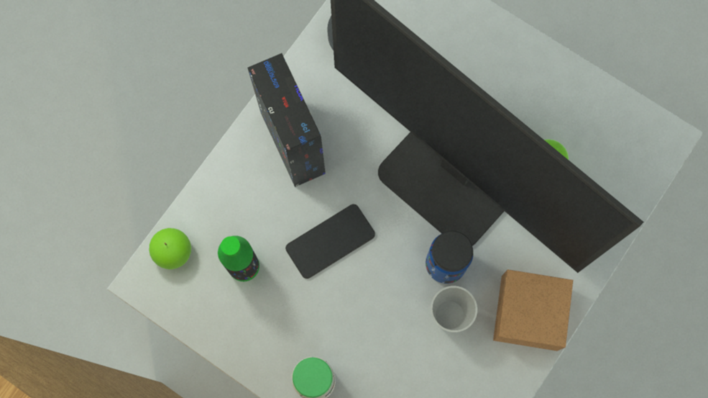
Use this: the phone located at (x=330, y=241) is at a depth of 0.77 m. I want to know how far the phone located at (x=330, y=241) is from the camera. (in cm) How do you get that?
Depth: about 77.0 cm (from the question)
So the depth is 77.0 cm.
